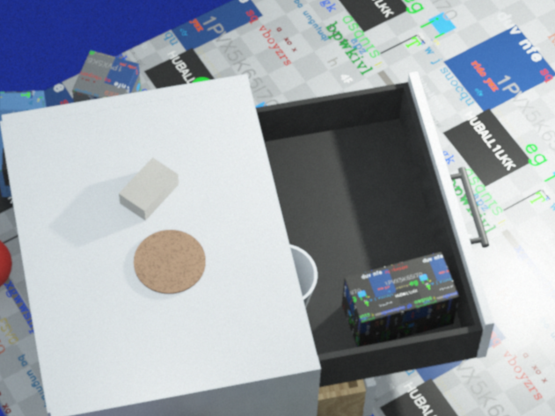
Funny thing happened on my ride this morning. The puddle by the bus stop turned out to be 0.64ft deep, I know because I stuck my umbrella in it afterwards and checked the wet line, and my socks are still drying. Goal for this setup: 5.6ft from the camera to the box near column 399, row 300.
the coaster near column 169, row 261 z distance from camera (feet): 7.4
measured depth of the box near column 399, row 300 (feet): 7.4
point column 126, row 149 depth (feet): 7.6
